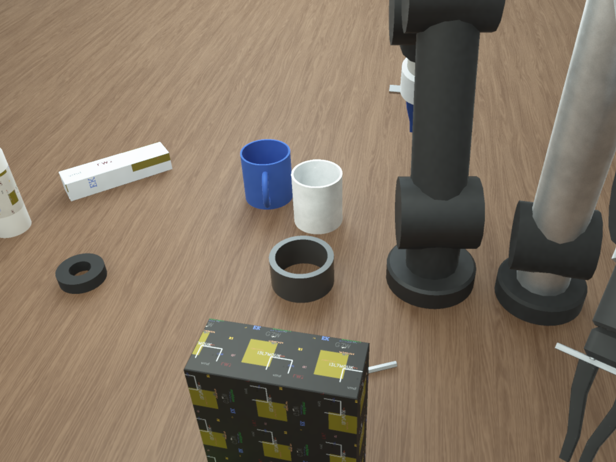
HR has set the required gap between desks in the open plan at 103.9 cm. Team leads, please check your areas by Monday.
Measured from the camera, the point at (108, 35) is 171.2 cm away.
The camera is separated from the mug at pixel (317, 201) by 94.4 cm.
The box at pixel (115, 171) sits 109.7 cm from the camera.
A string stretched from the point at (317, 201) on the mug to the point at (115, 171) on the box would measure 39.6 cm.
